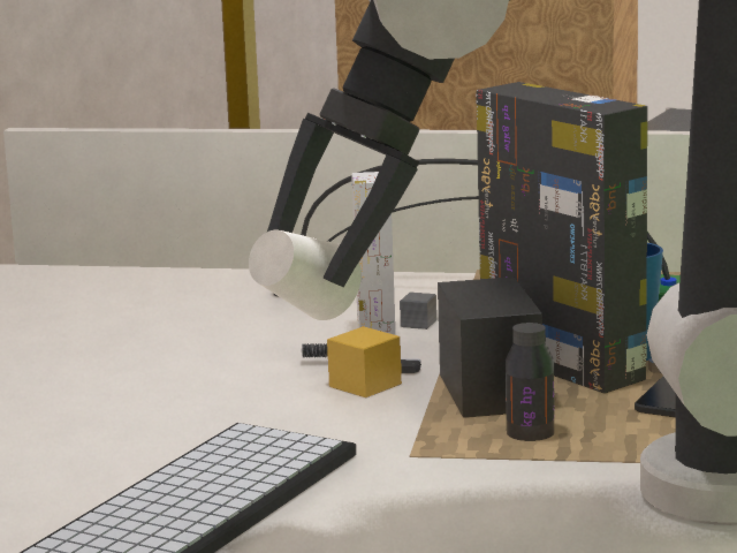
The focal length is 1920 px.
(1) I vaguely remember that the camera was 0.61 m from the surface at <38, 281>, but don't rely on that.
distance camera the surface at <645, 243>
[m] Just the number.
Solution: 1.88
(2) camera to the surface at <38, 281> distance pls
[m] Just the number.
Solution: 2.34
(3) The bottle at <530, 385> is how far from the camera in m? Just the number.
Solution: 1.76
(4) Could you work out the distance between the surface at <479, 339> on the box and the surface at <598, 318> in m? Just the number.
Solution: 0.13
